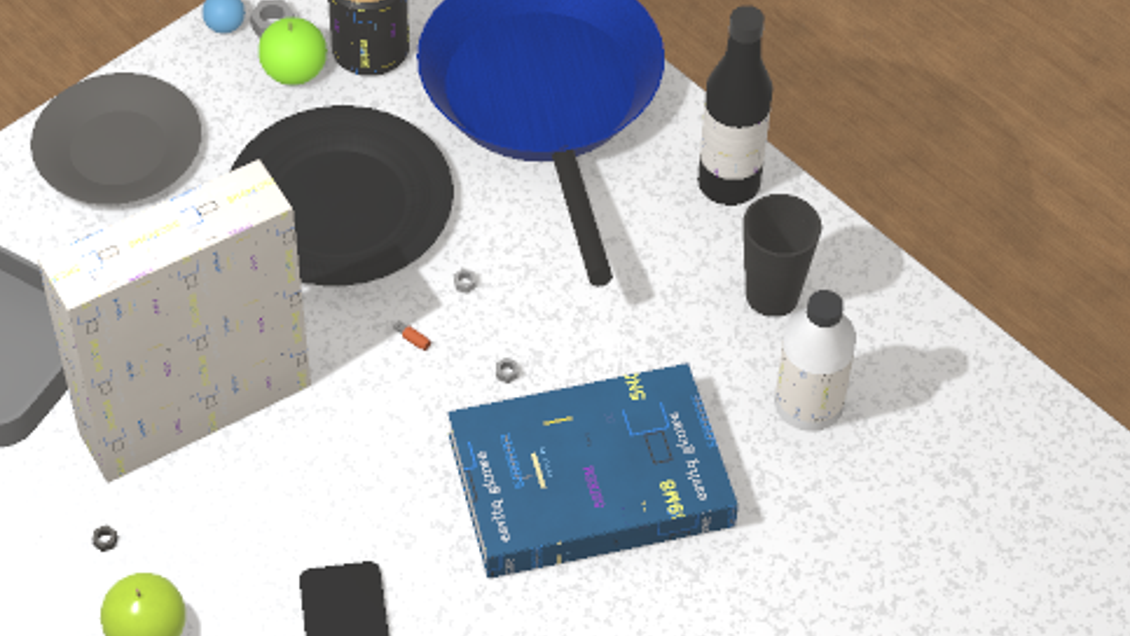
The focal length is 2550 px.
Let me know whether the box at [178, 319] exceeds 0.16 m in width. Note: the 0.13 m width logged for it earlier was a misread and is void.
yes
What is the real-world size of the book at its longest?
0.22 m
